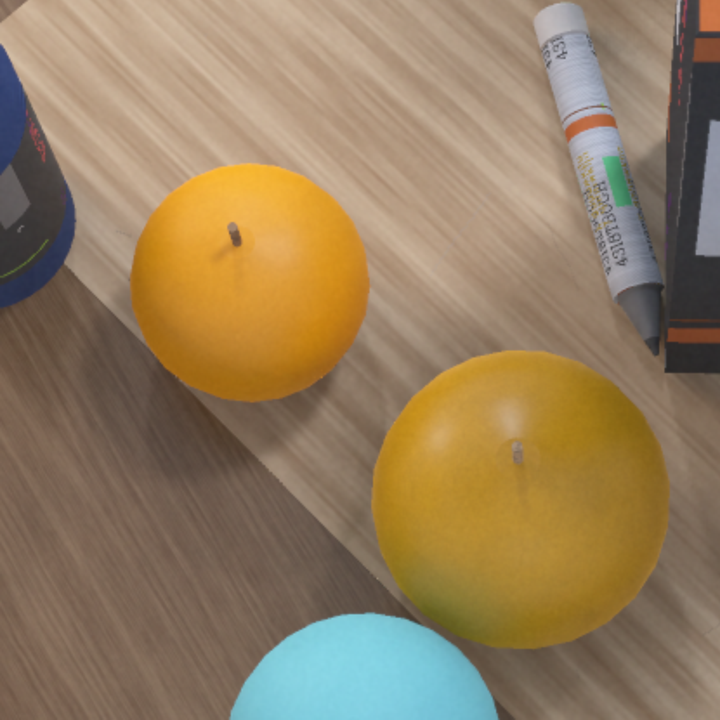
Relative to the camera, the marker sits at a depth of 720 mm.
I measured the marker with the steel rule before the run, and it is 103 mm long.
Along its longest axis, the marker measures 103 mm.
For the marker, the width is 14 mm.
